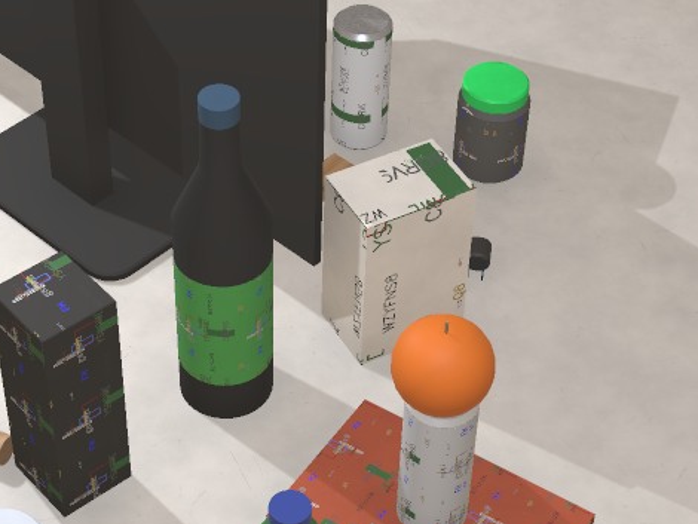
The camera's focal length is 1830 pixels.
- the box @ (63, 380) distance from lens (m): 1.3
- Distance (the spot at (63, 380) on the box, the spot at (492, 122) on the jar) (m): 0.51
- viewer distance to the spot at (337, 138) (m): 1.7
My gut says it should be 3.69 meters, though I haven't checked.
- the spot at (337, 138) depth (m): 1.7
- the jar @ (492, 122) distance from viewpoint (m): 1.62
